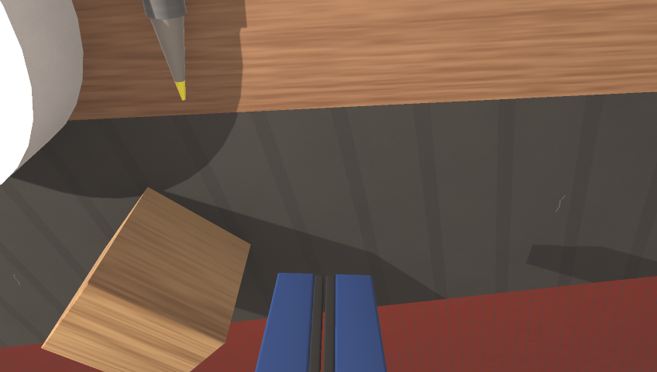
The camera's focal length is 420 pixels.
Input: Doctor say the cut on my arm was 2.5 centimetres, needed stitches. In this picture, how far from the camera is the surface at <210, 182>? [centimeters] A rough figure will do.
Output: 14 centimetres
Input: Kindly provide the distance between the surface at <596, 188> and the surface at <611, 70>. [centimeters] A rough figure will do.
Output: 4 centimetres
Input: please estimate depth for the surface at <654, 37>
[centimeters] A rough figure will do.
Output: 11 centimetres
